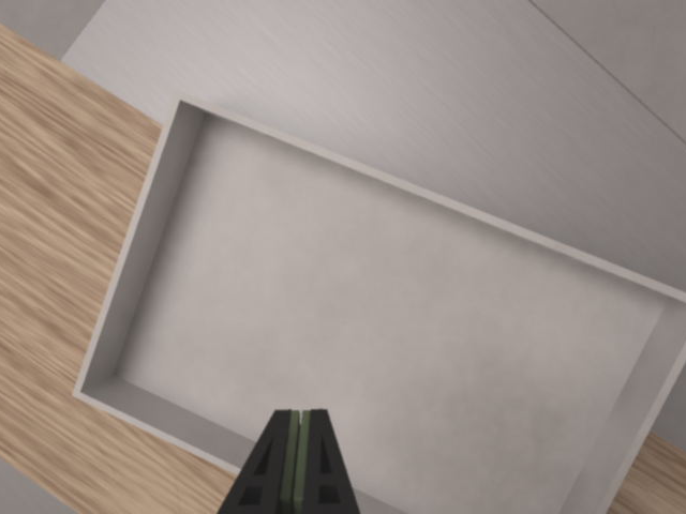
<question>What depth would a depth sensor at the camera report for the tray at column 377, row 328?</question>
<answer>In camera coordinates, the tray at column 377, row 328 has a depth of 27.8 centimetres.</answer>
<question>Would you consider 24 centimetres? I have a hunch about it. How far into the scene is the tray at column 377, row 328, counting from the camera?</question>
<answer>The tray at column 377, row 328 sits 27.8 centimetres from the camera.</answer>
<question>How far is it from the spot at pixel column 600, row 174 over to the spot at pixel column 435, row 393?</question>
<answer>A straight line from the spot at pixel column 600, row 174 to the spot at pixel column 435, row 393 would be 14.5 centimetres long.</answer>
